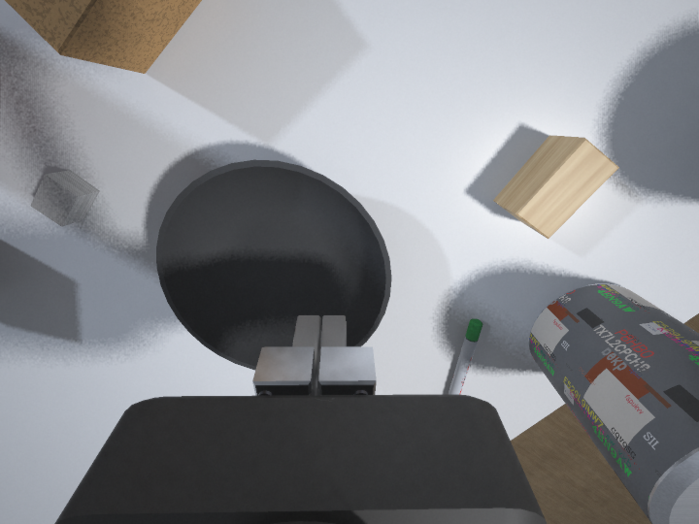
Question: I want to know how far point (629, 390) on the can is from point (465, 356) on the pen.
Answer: 9.1 cm

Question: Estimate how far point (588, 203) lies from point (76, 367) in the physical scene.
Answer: 37 cm

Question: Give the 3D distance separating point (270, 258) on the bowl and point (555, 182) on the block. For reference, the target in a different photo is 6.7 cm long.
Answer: 15.9 cm

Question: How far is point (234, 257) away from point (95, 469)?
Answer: 12.8 cm

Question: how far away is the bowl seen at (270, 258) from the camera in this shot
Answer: 20.5 cm

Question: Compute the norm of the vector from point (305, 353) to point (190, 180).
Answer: 12.7 cm

